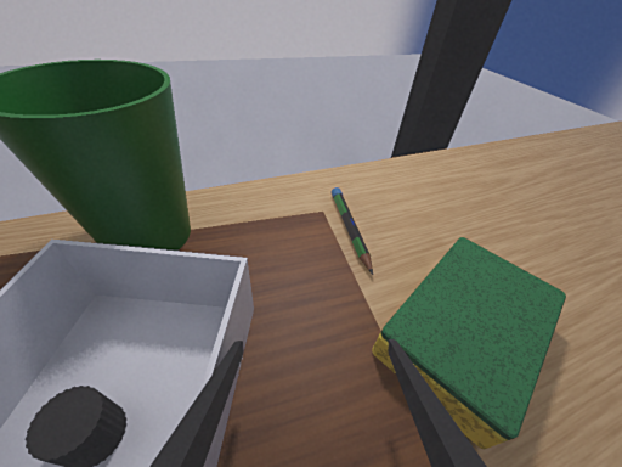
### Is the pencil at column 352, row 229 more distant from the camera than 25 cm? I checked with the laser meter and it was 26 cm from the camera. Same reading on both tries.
yes

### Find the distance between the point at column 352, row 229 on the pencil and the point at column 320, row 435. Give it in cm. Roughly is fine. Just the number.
16

